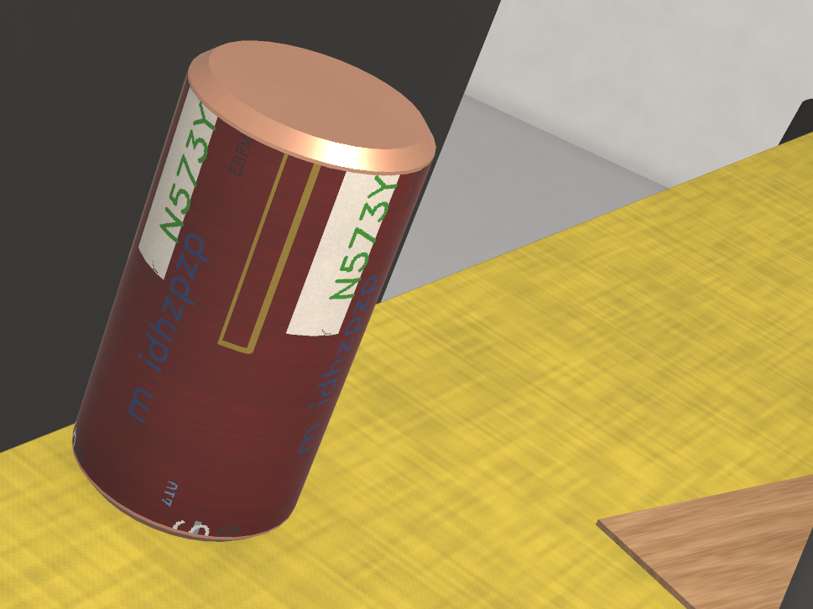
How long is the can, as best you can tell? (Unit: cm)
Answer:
approx. 13.3 cm
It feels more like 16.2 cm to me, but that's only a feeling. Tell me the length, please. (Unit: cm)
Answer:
approx. 13.3 cm
